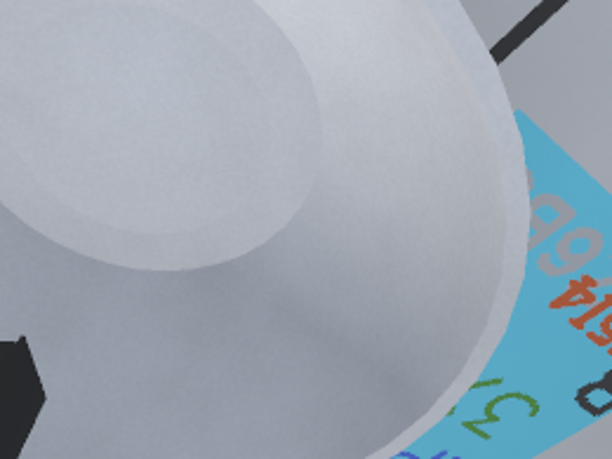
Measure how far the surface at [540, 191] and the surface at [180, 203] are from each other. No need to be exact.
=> around 3 inches
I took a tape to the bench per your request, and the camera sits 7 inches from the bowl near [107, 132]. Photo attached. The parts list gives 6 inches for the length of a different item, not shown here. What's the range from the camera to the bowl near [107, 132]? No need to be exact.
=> 7 inches
